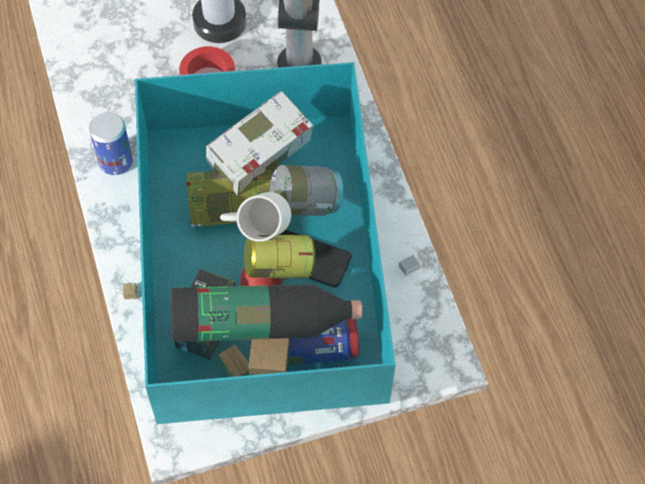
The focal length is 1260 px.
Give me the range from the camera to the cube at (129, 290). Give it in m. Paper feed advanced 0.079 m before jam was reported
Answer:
2.24 m
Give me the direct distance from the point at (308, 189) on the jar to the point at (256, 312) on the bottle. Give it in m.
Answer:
0.29 m
